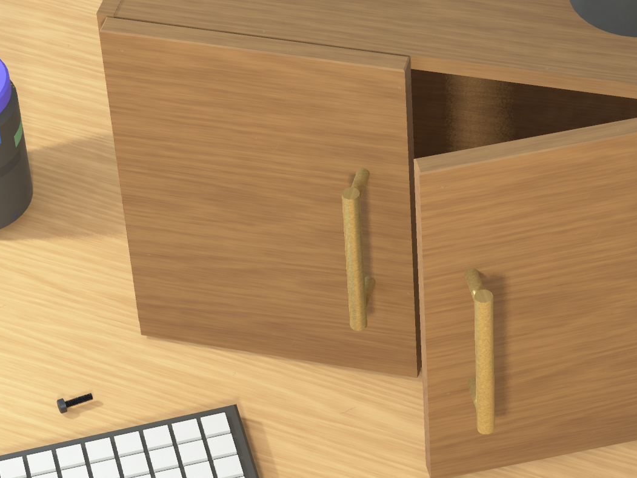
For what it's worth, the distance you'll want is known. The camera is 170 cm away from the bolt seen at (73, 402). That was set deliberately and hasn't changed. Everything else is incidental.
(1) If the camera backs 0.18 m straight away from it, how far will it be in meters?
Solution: That would be 1.88 m.
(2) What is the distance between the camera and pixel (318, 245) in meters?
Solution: Depth: 1.65 m.
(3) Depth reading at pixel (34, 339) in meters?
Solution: The depth is 1.75 m.
